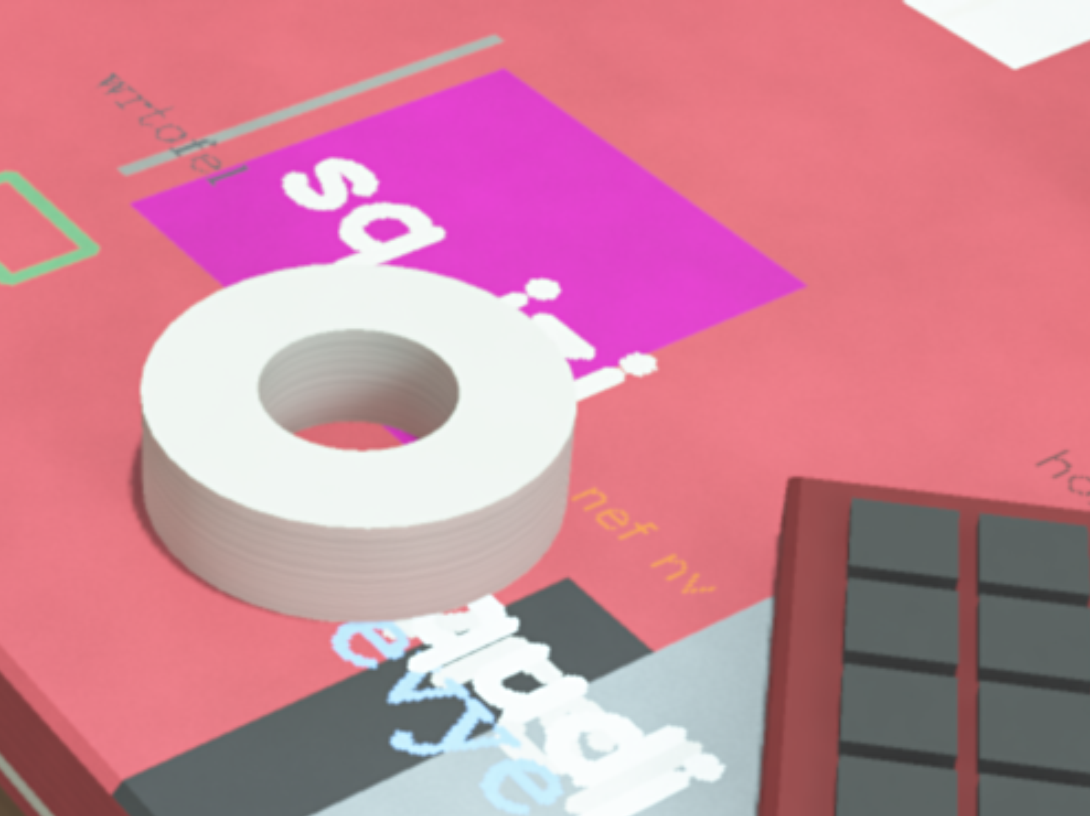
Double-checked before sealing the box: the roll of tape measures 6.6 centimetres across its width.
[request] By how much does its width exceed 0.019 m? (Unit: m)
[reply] It works out to 0.047 m.
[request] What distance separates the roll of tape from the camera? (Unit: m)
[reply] 0.454 m.
